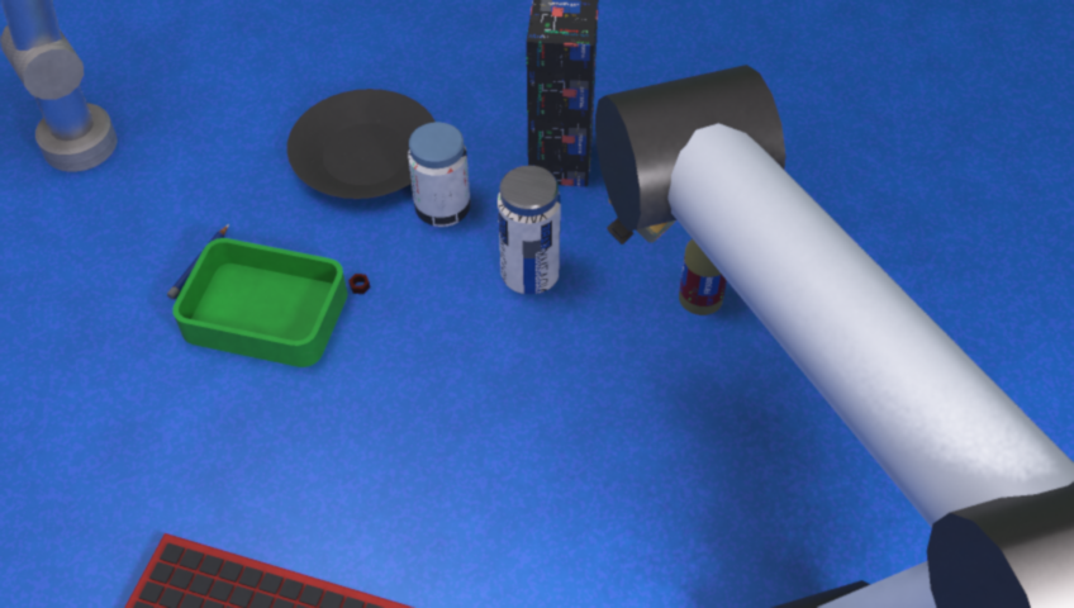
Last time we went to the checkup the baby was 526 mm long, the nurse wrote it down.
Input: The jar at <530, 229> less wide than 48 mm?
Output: no
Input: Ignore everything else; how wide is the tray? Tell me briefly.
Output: Close to 159 mm.
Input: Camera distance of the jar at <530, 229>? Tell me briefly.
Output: 1179 mm, roughly.
